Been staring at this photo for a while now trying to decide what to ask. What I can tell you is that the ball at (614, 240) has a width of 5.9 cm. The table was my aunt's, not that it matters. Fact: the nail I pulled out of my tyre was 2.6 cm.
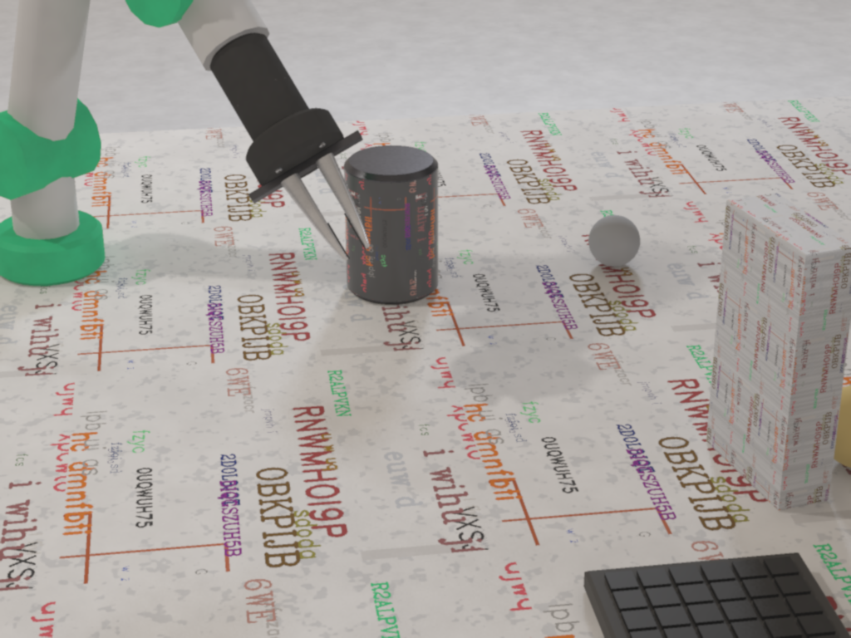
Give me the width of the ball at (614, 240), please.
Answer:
5.9 cm
